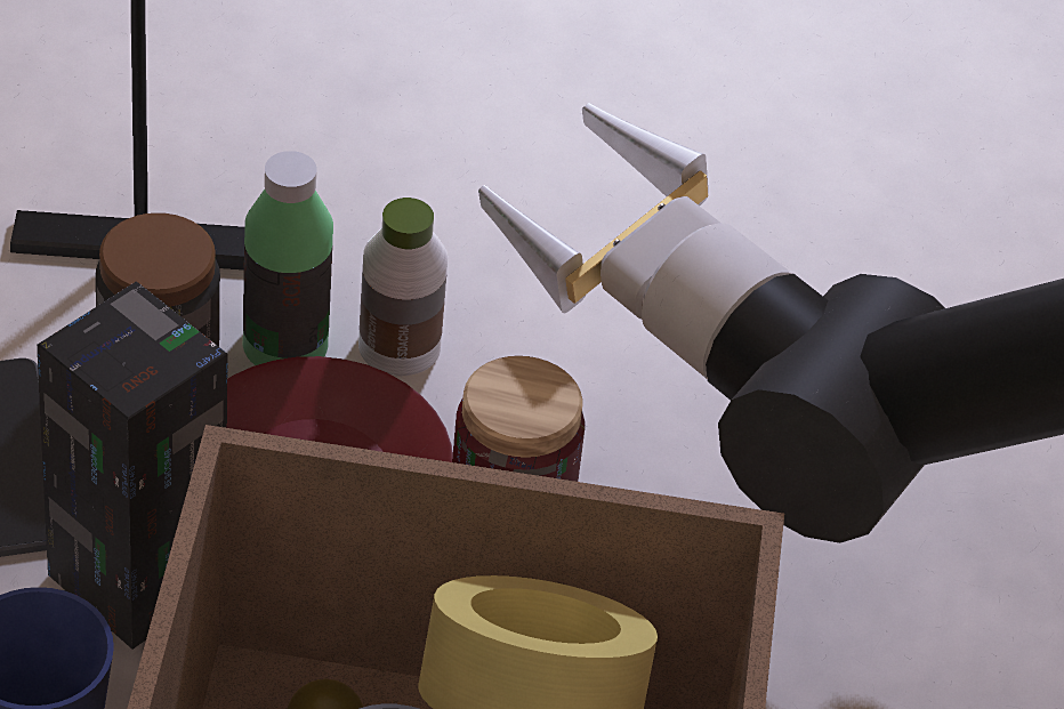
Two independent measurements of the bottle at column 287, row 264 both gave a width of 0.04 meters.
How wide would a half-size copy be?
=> 0.02 meters.
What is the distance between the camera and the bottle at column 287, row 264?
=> 1.47 meters.
